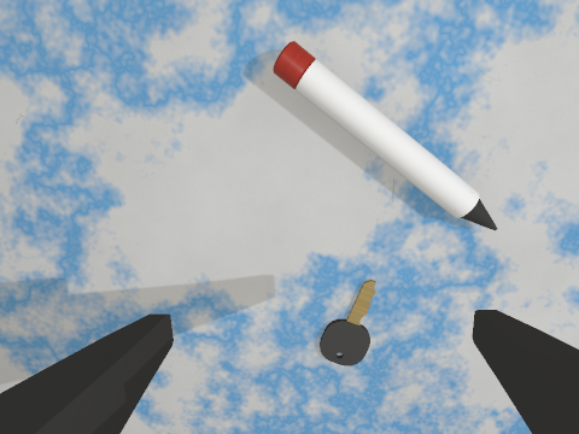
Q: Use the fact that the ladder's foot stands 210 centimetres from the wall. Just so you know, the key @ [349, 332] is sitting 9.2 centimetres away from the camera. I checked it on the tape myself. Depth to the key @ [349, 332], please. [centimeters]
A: 9.2
